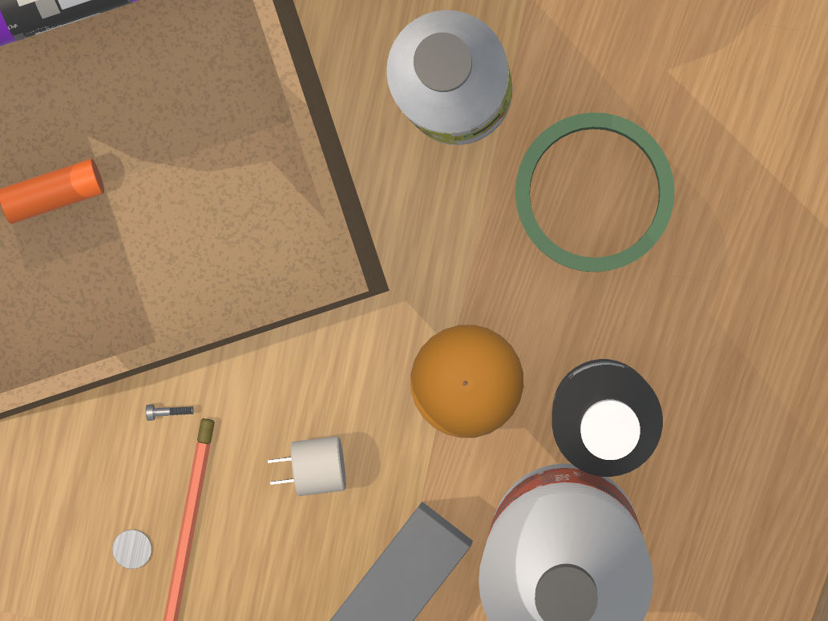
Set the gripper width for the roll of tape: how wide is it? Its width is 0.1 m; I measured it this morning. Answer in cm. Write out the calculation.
True size ~ 10.0 cm (your figure)
There's nothing to calculate: the width is 10.0 cm.
